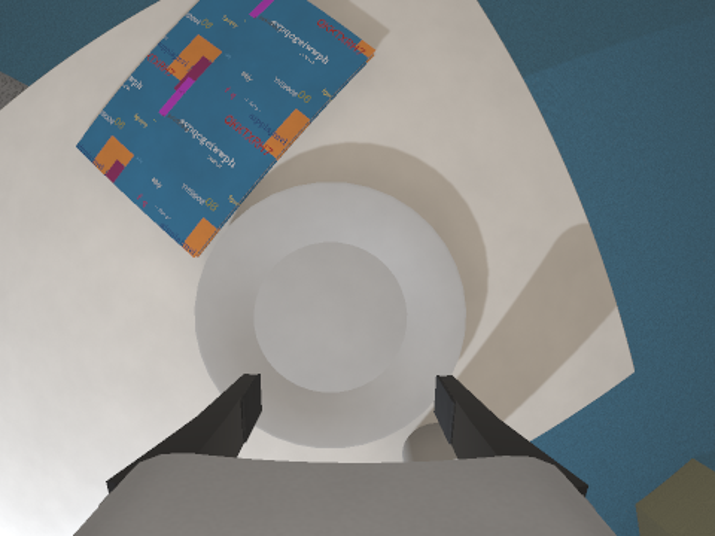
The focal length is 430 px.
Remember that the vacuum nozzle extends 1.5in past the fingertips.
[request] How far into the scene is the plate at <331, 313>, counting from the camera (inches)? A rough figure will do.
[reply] Relative to the camera, the plate at <331, 313> sits at a depth of 15in.
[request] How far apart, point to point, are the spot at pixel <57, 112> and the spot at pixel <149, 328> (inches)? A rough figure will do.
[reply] Between the spot at pixel <57, 112> and the spot at pixel <149, 328>, the distance is 10in.
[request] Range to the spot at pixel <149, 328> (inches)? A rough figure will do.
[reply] Measured from the camera, the spot at pixel <149, 328> is 15in away.
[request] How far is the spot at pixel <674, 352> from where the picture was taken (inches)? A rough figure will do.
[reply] The camera sees the spot at pixel <674, 352> at a depth of 54in.
